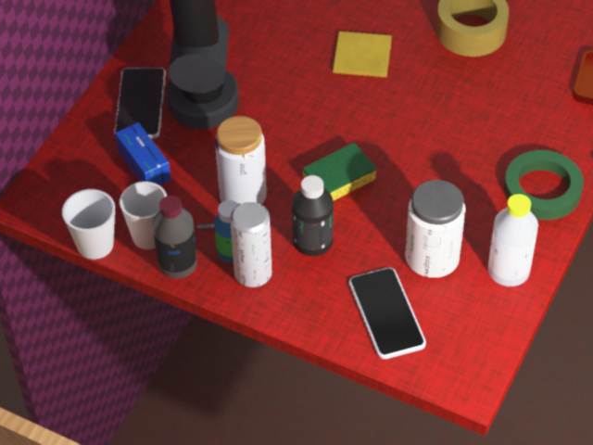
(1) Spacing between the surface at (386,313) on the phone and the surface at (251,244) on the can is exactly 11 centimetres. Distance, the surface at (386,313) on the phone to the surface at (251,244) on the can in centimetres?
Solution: 11
